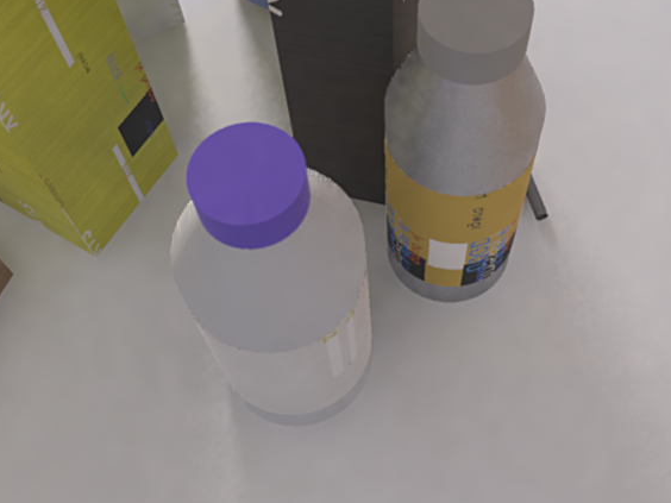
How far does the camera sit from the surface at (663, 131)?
37 centimeters.
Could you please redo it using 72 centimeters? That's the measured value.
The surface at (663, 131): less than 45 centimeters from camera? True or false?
False.
